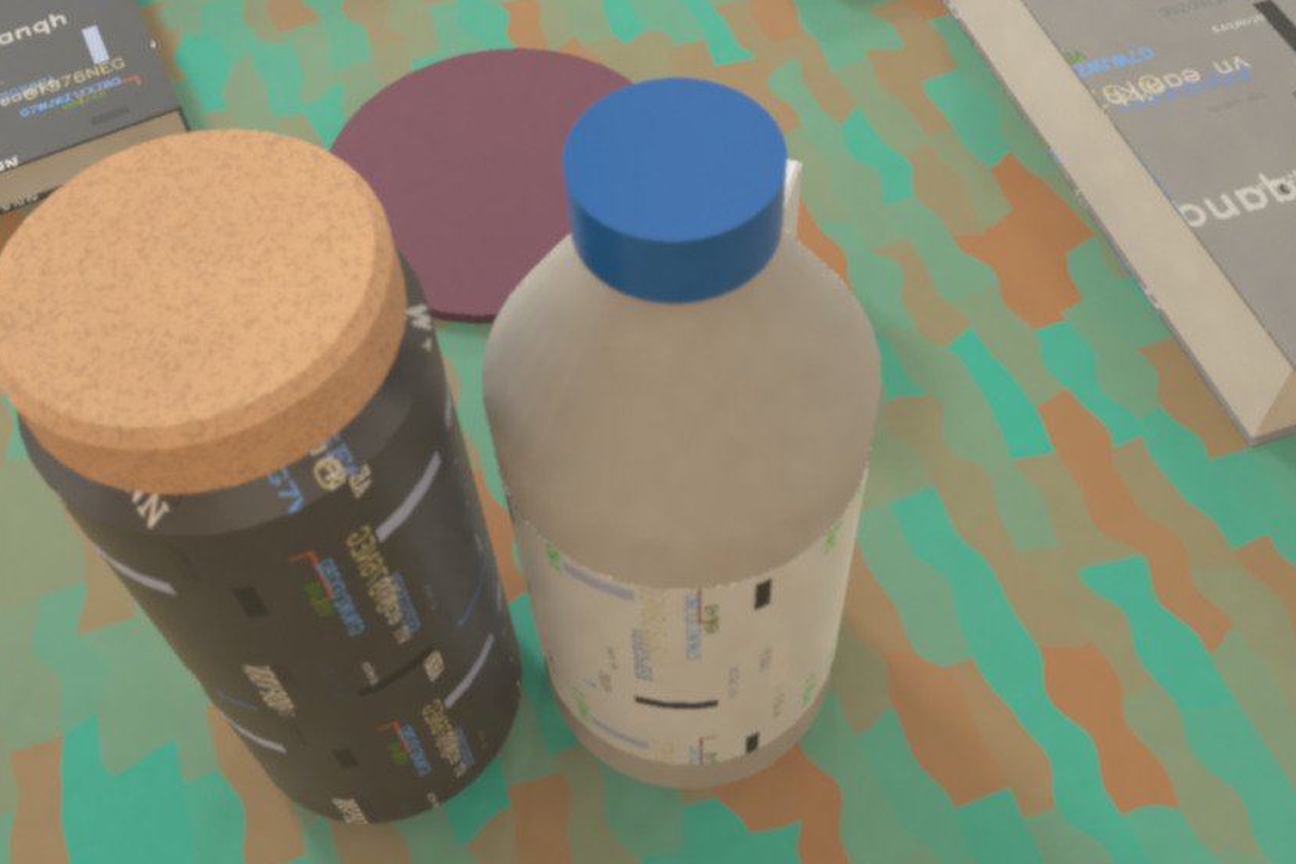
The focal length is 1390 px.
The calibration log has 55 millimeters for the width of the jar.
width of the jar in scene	55 millimeters
